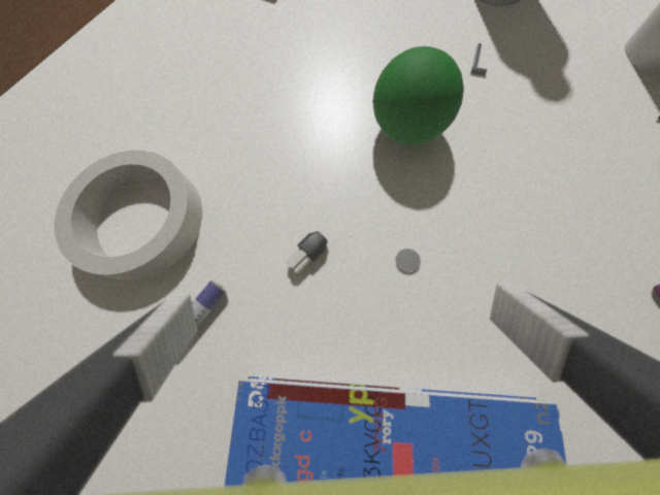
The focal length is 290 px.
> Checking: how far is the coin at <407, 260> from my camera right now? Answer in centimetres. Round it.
22cm
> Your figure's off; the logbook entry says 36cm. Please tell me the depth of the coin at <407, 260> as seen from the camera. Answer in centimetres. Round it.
36cm
